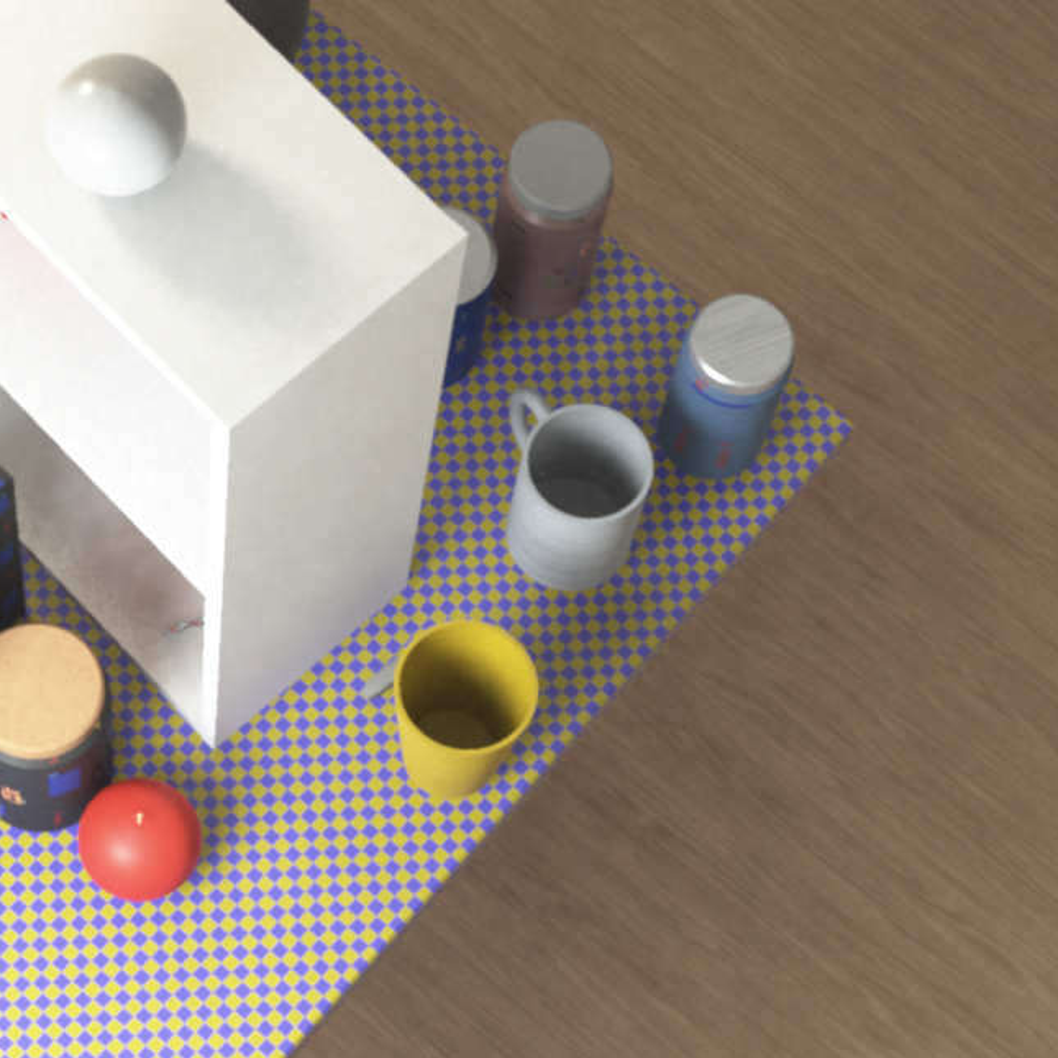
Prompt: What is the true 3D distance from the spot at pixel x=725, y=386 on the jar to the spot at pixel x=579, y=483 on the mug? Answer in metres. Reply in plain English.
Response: About 0.14 m.

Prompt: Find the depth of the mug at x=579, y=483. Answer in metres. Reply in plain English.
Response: 2.12 m, roughly.

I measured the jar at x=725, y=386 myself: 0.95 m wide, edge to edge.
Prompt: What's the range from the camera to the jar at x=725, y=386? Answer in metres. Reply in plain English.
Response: That's 2.01 m.

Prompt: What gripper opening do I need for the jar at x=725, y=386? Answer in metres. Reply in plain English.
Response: It looks closer to 0.06 m, so I'd double-check that 0.95 m.

